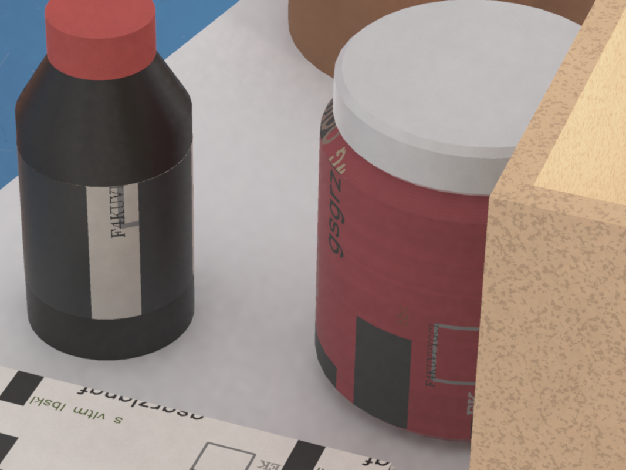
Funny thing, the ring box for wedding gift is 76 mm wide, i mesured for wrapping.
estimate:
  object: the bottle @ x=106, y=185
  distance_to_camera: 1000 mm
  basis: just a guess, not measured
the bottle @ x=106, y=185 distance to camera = 668 mm
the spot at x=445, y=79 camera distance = 646 mm
